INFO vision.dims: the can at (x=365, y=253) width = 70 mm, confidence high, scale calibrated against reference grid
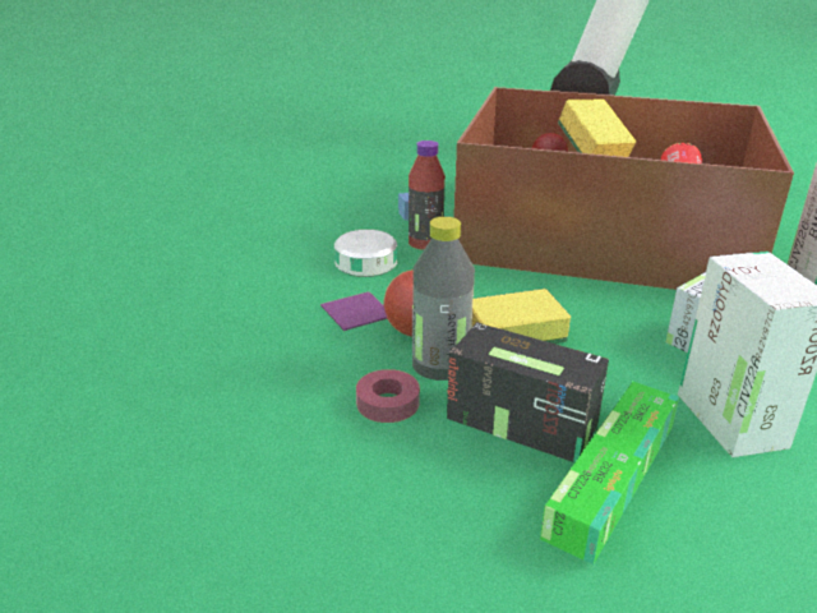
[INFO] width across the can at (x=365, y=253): 70 mm.
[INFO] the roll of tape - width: 53 mm.
